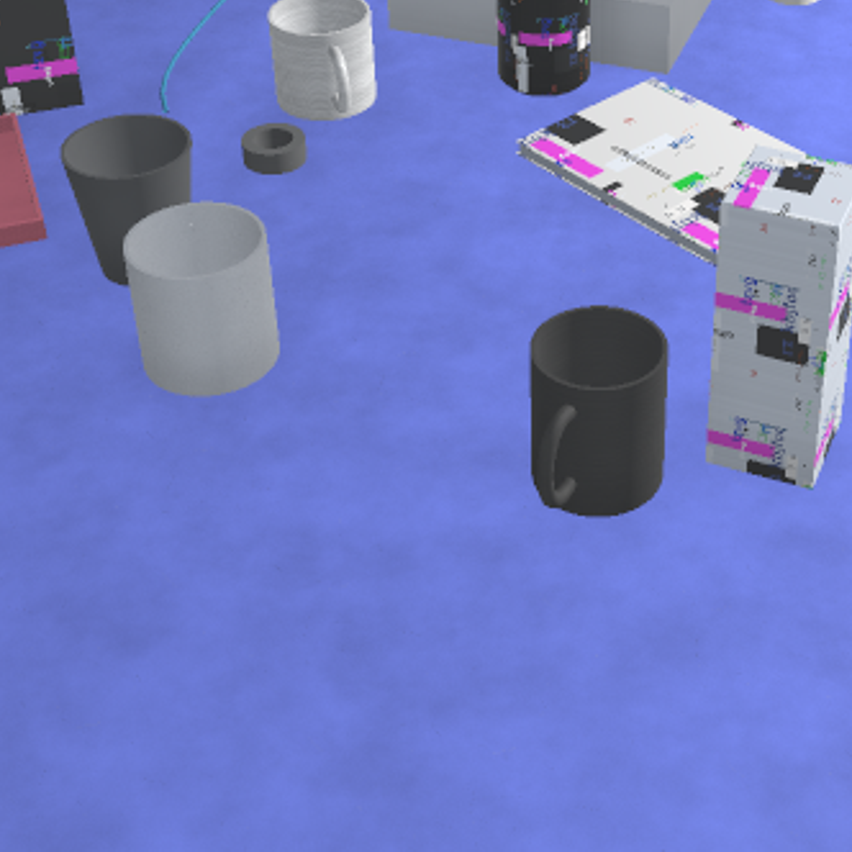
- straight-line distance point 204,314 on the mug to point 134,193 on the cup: 13.3 centimetres
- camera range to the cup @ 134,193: 118.7 centimetres
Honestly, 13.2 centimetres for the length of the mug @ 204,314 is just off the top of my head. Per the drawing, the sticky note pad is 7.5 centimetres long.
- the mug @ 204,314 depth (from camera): 110.7 centimetres
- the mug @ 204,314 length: 13.3 centimetres
